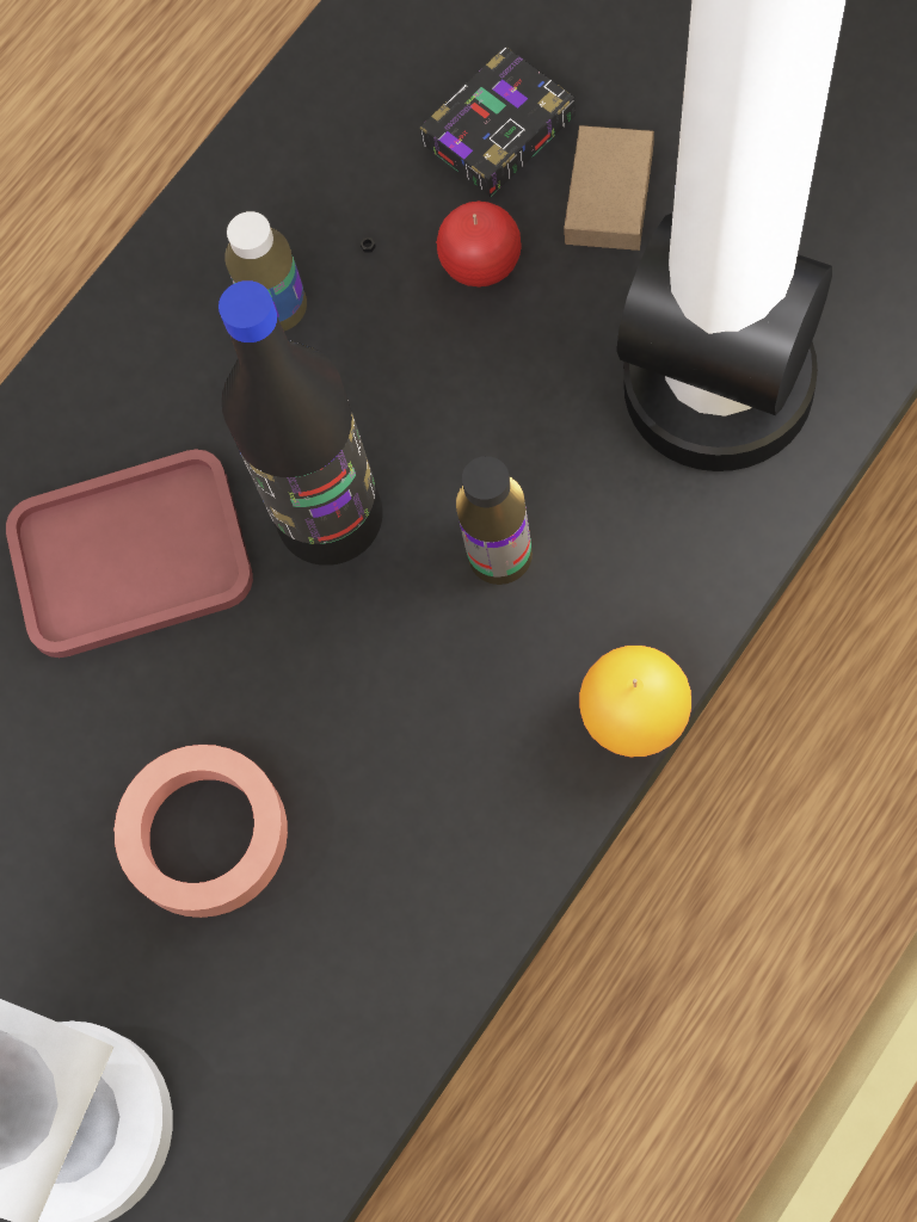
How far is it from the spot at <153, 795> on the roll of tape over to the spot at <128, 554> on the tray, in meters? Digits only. 0.19
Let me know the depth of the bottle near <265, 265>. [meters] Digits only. 1.31
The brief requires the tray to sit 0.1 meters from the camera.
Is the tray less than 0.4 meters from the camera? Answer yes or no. No.
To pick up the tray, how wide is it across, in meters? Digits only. 0.16
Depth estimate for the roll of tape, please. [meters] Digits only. 1.24
